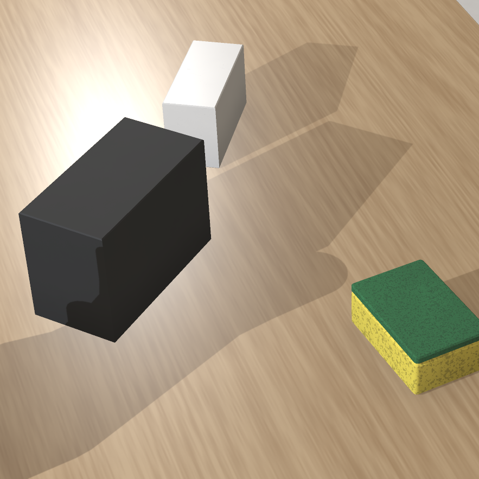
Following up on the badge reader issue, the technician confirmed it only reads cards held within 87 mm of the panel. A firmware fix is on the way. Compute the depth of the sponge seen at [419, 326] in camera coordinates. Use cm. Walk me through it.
True size ≈ 9.4 cm
Edges: (377, 274), (463, 376)
Apparent size = √((463 - 377)² + (376 - 274)²) = 133 px
Focal length ≈ 1600 px
Distance = focal length × true size / apparent size = 1600 × 9.4 / 133 = 113.1 cm
